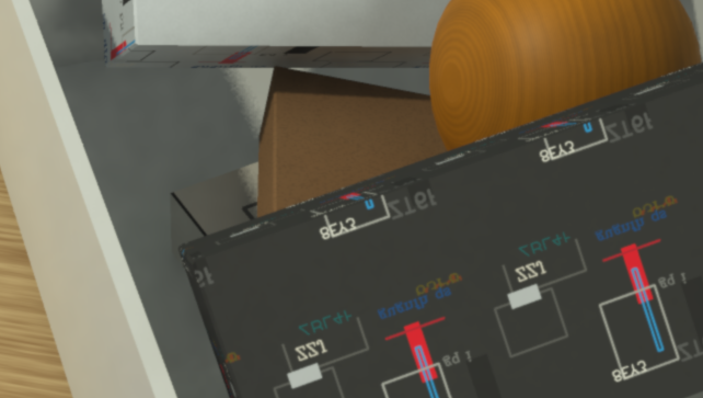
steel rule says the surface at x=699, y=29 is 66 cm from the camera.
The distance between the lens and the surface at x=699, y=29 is 66 cm.
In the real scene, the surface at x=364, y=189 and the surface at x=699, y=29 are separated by 25.8 cm, point to point.
